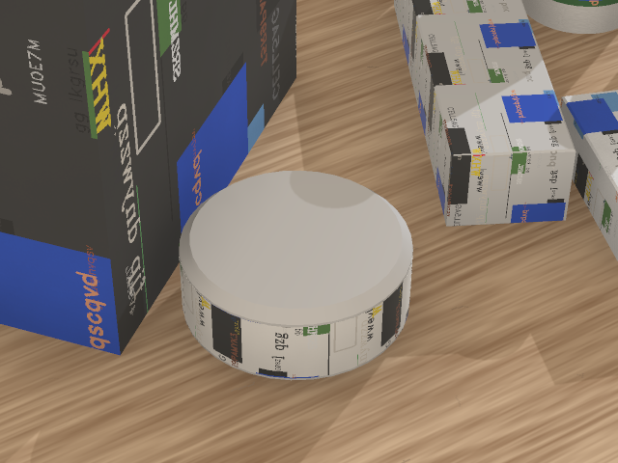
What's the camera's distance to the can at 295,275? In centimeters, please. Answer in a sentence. The can at 295,275 has a depth from the camera of 53.6 cm.
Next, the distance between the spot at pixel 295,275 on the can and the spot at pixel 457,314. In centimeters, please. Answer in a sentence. The direct distance between the spot at pixel 295,275 on the can and the spot at pixel 457,314 works out to 7.2 cm.
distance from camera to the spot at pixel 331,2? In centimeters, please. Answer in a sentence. The z-distance from the camera to the spot at pixel 331,2 is 73.9 cm.
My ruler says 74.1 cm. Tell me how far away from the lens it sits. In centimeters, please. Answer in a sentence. The z-distance from the camera to the spot at pixel 331,2 is 74.1 cm.
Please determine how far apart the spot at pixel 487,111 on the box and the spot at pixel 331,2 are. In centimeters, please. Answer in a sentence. The distance from the spot at pixel 487,111 on the box to the spot at pixel 331,2 is 15.7 cm.
